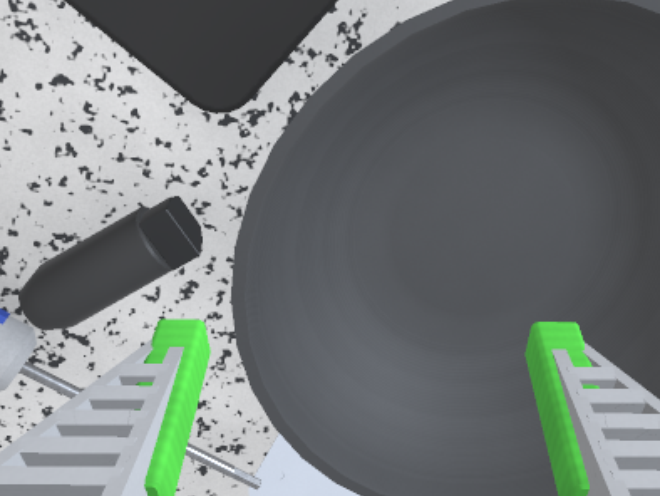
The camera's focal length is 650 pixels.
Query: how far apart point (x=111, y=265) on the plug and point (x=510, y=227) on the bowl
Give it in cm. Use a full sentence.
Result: A string stretched from point (x=111, y=265) on the plug to point (x=510, y=227) on the bowl would measure 10.8 cm.
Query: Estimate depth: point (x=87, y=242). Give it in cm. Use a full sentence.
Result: The distance from the camera to point (x=87, y=242) is 16.8 cm.
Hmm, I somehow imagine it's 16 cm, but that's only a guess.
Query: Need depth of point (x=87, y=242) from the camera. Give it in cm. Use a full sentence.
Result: In camera coordinates, point (x=87, y=242) has a depth of 16.8 cm.
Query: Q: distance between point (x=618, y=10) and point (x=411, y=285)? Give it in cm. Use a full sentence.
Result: A straight line from point (x=618, y=10) to point (x=411, y=285) would be 9.3 cm long.
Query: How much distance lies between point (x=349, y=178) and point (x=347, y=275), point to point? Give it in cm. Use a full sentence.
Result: Measured in 3D, the distance from point (x=349, y=178) to point (x=347, y=275) is 2.9 cm.
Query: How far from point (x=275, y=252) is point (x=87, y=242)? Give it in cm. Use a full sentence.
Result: In the real scene, point (x=87, y=242) and point (x=275, y=252) are separated by 4.8 cm, point to point.
